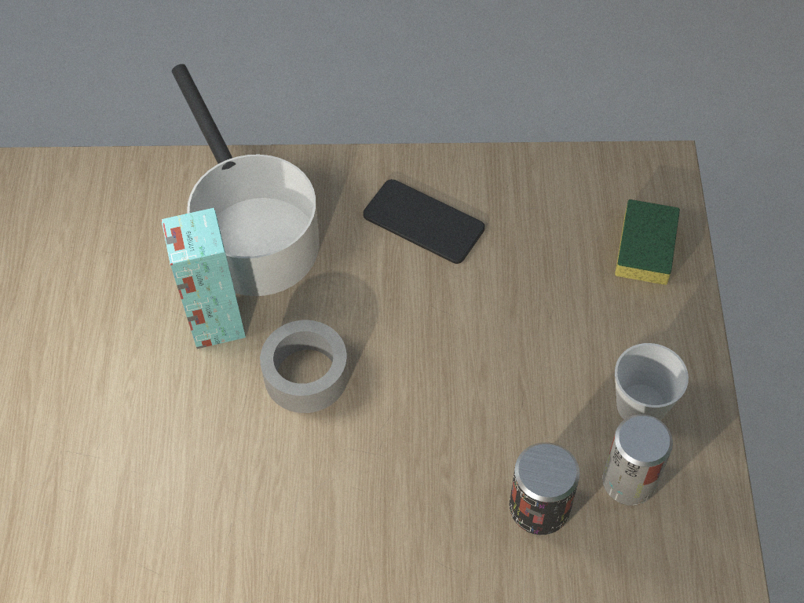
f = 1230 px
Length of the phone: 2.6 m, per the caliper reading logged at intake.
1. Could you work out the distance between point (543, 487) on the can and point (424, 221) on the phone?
0.47 m.
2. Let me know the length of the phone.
It looks closer to 0.16 m, so I'd double-check that 2.6 m.
